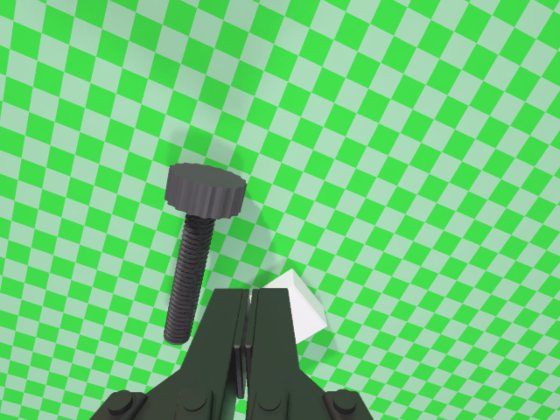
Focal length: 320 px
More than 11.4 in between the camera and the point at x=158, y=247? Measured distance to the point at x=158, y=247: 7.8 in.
No.
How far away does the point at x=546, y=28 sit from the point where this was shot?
About 6.3 in.
